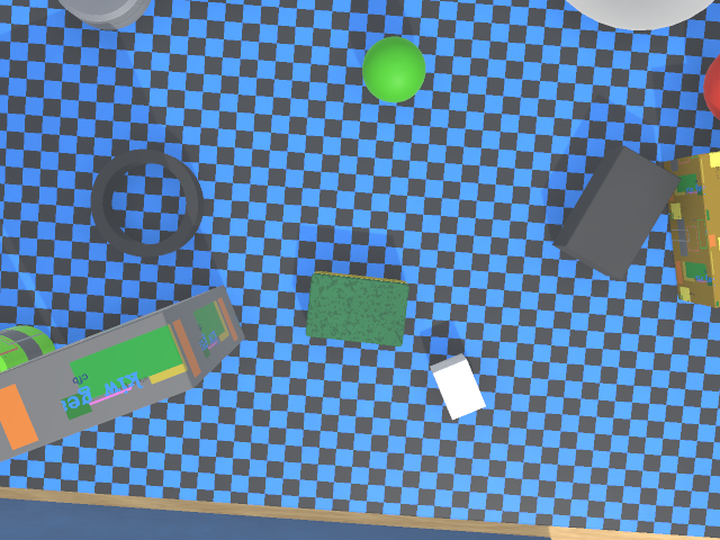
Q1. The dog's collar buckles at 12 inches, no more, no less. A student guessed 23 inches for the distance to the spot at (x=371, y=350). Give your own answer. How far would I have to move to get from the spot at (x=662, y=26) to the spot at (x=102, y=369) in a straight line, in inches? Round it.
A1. 22

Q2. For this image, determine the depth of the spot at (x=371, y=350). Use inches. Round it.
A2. 26

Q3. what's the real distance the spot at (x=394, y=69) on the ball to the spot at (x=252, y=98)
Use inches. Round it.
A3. 6

